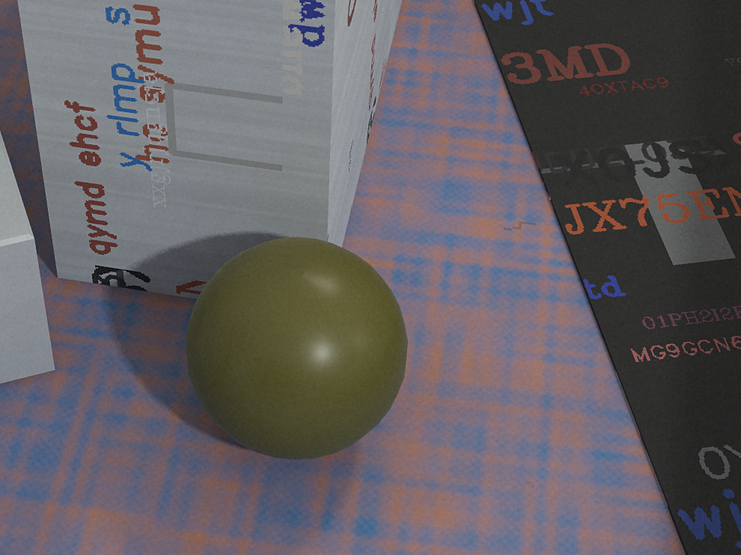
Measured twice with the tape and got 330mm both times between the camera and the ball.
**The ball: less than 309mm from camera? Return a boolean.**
false

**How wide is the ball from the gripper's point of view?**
47mm

